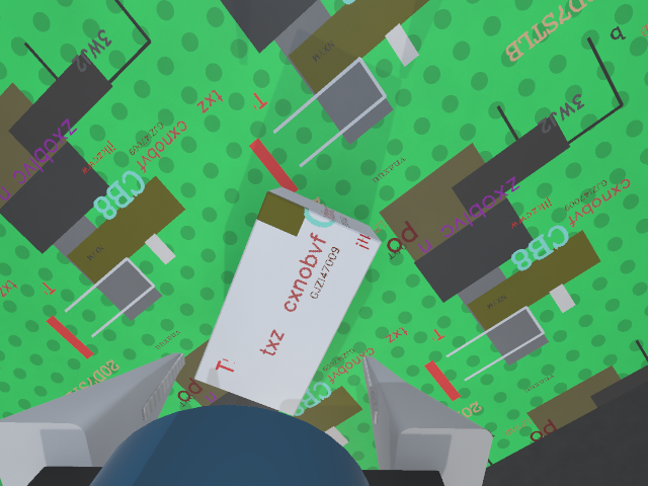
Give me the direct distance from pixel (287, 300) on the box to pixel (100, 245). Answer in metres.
0.14m
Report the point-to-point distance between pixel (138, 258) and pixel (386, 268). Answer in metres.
0.16m
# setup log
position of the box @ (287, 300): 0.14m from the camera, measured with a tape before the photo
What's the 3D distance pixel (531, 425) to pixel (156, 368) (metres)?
0.25m
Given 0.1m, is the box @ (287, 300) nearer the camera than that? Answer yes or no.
no
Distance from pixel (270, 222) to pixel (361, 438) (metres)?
0.18m
